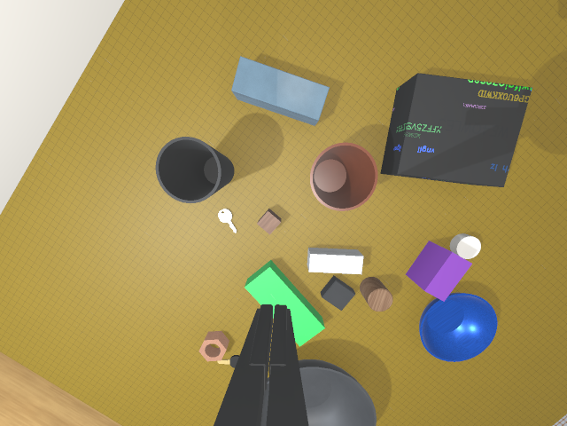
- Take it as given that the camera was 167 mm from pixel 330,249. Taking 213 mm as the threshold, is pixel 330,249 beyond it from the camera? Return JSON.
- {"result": false}
